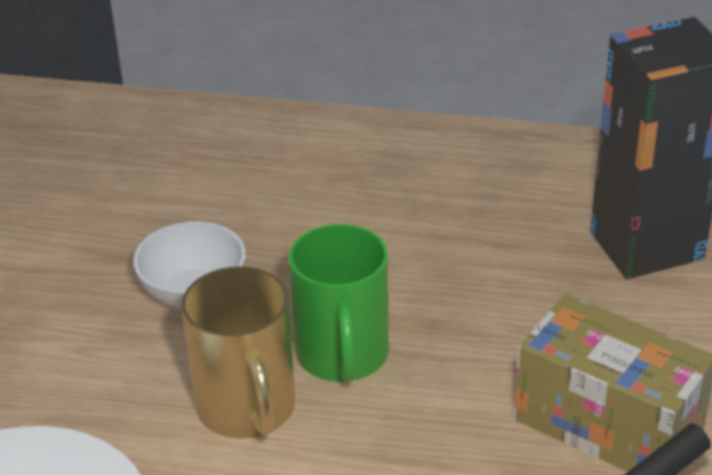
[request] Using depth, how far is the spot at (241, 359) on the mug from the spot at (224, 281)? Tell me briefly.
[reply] Close to 75 mm.
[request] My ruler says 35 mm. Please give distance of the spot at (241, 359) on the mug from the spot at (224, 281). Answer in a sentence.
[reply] You said it's 35 mm.
